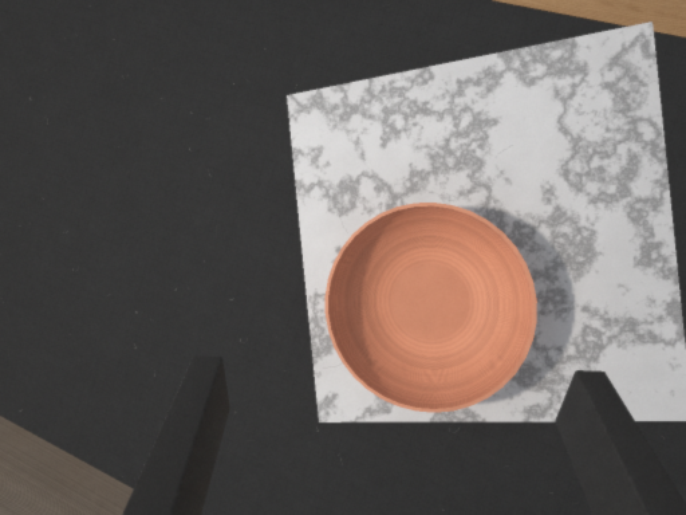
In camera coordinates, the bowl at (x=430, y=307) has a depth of 45.4 cm.
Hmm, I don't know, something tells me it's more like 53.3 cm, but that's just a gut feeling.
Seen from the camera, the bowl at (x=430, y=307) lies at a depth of 45.4 cm.
